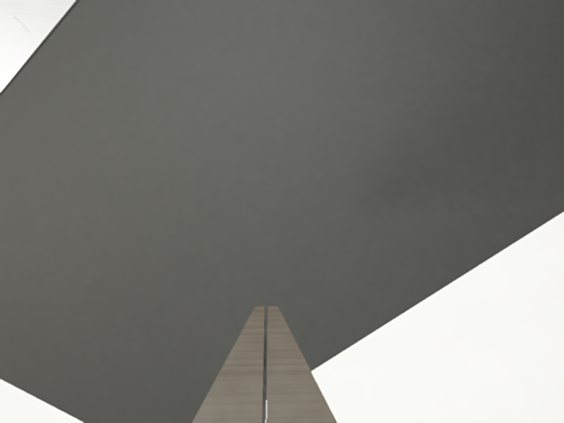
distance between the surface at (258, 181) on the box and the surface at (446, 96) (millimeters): 53
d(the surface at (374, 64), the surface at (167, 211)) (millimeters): 68
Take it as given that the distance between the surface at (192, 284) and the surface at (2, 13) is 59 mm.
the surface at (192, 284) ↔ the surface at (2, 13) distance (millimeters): 59
